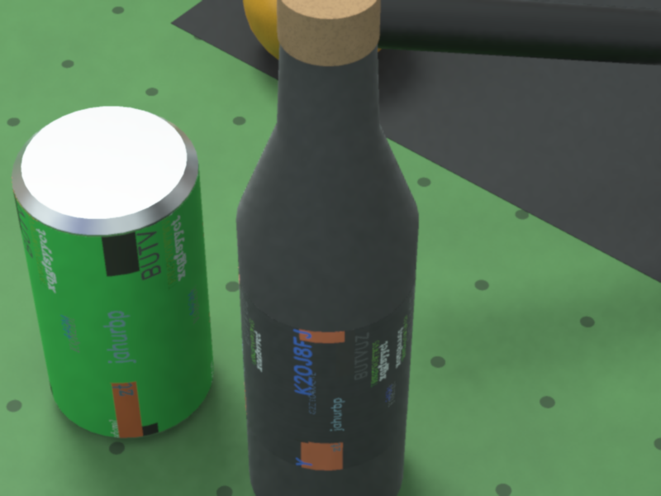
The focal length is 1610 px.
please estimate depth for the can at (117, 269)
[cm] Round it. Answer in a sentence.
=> Relative to the camera, the can at (117, 269) sits at a depth of 56 centimetres.
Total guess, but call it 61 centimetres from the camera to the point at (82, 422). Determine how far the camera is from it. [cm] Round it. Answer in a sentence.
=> The range from the camera to the point at (82, 422) is 63 centimetres.
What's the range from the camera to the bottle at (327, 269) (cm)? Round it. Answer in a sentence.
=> Measured from the camera, the bottle at (327, 269) is 50 centimetres away.
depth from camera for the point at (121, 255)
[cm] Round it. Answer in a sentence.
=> Along the camera's viewing axis, the point at (121, 255) is 56 centimetres out.
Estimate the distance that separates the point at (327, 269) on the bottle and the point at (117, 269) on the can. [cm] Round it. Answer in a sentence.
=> Between the point at (327, 269) on the bottle and the point at (117, 269) on the can, the distance is 9 centimetres.
